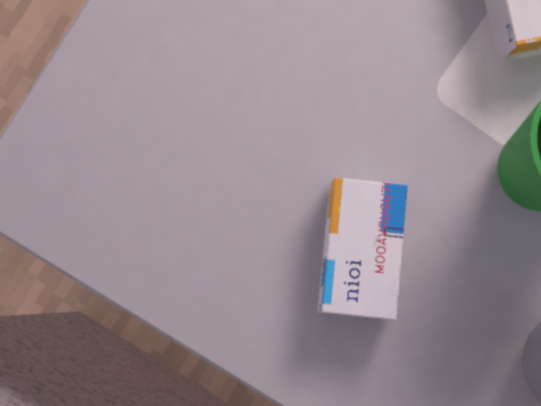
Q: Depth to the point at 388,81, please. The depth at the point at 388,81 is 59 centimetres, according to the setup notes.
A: 59 centimetres.
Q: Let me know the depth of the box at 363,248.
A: 54.8 centimetres.
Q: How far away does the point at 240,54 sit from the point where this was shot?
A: 58.9 centimetres.
